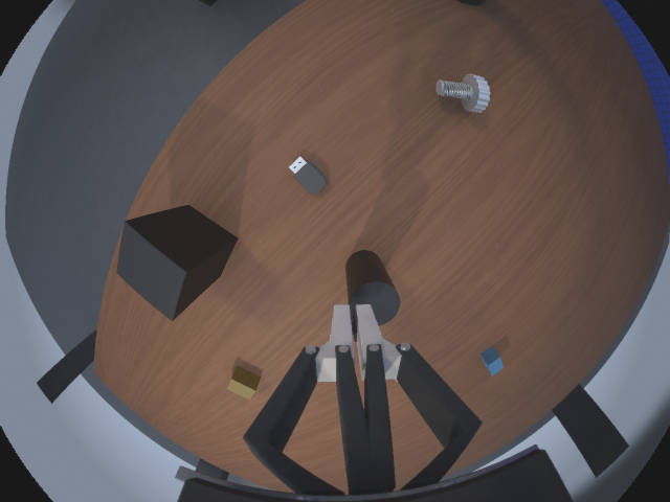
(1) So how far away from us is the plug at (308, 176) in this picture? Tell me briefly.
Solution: Roughly 19.6 centimetres from the viewpoint.
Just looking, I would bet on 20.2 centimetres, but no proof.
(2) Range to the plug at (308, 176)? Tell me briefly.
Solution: Somewhere near 19.6 centimetres.
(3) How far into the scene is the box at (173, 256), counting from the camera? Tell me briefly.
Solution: Estimated at 13.6 centimetres.
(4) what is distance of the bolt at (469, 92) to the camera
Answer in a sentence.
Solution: The depth is 15.4 centimetres.
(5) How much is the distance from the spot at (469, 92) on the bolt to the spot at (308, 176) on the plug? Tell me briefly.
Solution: About 17.1 centimetres apart.
